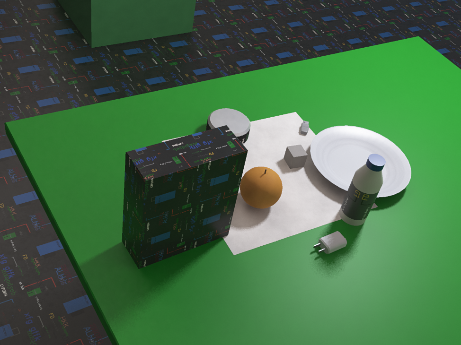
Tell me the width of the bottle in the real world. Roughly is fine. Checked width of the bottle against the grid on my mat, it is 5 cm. According to the information above, 5 cm.
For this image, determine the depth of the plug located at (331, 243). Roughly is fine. That's 102 cm.
